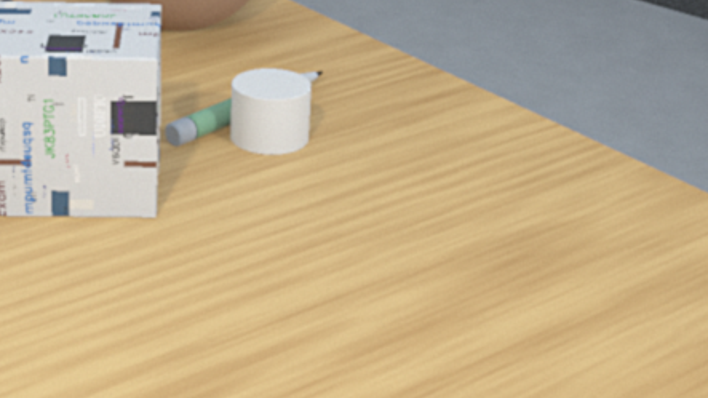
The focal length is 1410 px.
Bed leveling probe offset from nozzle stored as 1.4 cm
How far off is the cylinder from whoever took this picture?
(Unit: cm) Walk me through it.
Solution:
Physical size ≈ 3.6 cm
Endpoints: (233, 110), (309, 113)
Size in the image = √((309 - 233)² + (113 - 110)²) = 76 px
Depth = focal length × physical size / size in the image = 1410 × 3.6 / 76 = 66.8 cm
